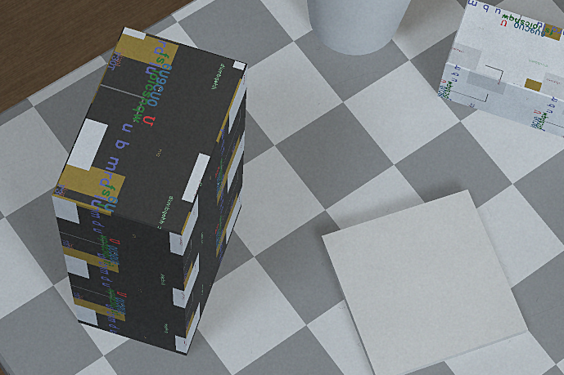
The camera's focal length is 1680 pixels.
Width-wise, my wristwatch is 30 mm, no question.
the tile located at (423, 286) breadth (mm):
88
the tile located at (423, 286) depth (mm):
926
